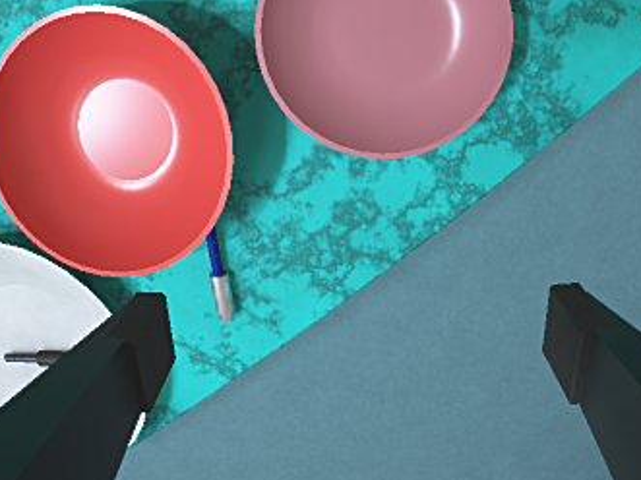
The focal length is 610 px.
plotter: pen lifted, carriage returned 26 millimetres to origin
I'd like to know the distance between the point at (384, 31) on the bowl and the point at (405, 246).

122 millimetres

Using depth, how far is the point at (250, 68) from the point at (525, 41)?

148 millimetres

